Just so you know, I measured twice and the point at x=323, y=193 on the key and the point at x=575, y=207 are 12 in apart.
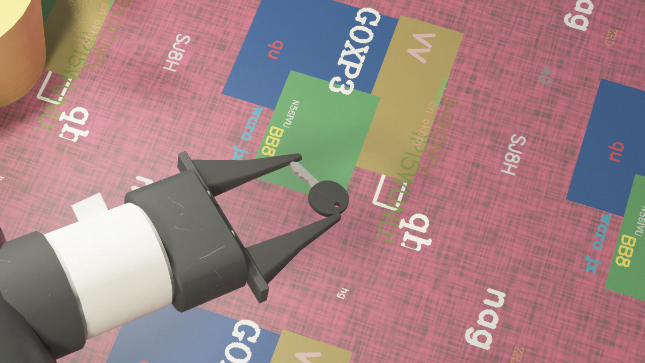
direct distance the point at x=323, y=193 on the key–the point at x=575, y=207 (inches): 12
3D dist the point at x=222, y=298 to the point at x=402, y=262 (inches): 6
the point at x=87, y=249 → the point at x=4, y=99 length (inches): 15
